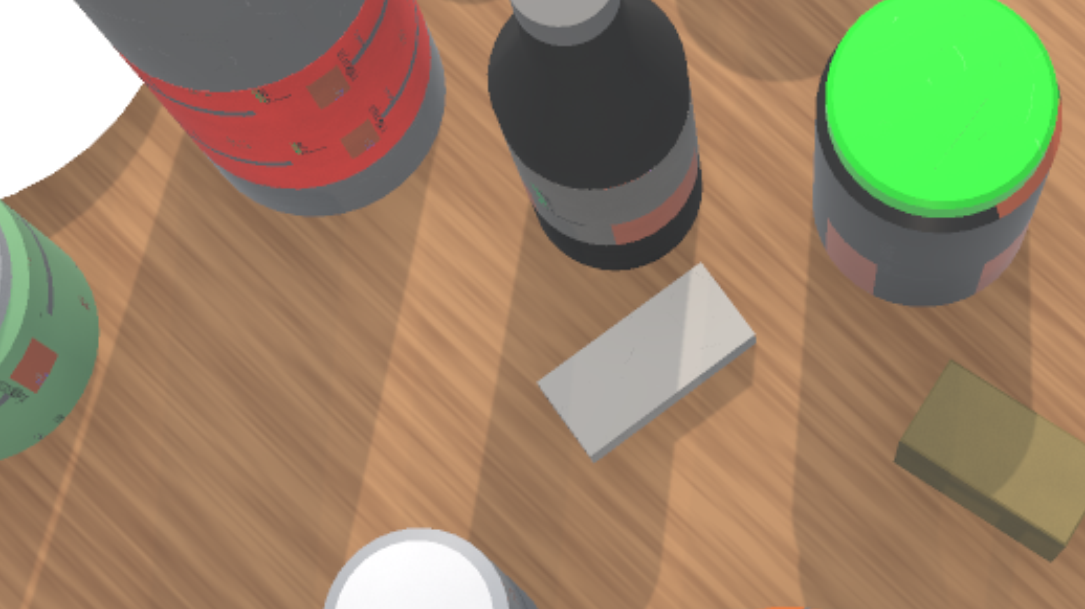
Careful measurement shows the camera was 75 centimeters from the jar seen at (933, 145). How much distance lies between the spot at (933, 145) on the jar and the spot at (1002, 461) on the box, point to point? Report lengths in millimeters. 121mm
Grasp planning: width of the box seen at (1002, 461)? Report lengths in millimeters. 61mm
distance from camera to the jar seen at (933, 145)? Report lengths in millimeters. 750mm
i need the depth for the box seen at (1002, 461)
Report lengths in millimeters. 806mm
